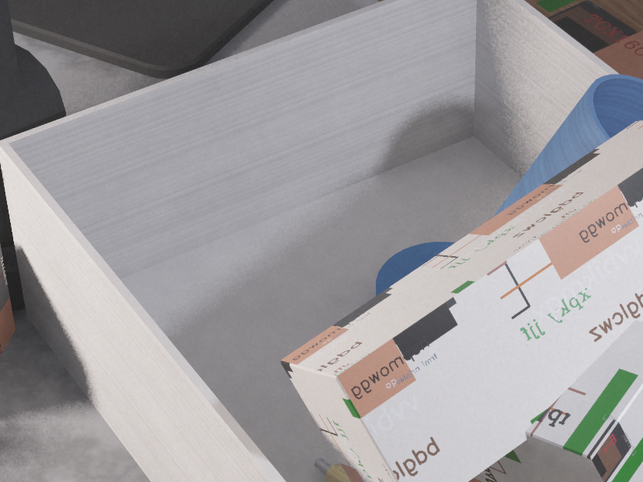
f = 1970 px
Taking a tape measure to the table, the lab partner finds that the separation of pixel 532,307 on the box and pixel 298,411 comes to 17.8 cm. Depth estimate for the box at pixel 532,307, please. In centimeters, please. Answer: approximately 62.4 cm
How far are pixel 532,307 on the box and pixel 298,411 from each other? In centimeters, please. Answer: 17.8 cm
